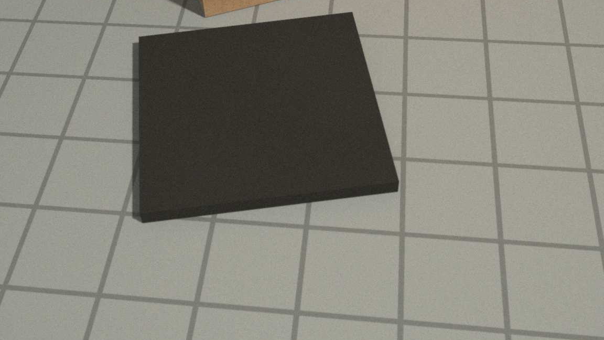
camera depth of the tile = 34.6 centimetres
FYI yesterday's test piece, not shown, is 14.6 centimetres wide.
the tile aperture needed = 10.6 centimetres
